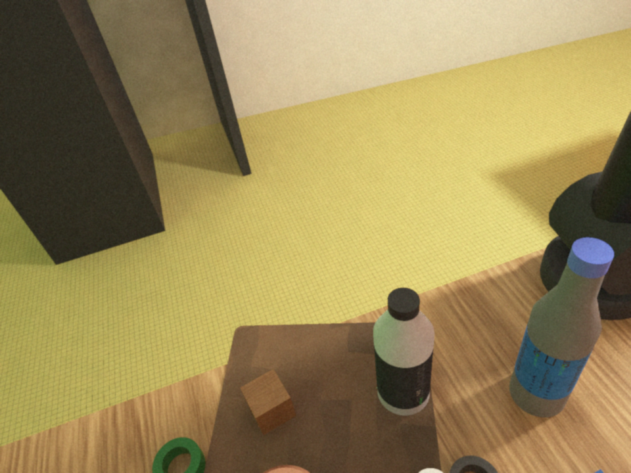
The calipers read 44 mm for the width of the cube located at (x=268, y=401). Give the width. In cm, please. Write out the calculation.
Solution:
Physical span ≈ 4.4 cm (given)
Answer: 4.4 cm
